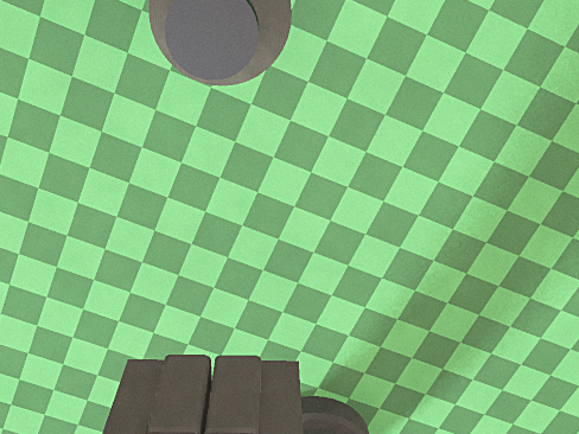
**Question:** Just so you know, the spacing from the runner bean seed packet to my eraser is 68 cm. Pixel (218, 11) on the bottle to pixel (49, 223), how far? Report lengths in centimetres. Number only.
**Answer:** 24.2

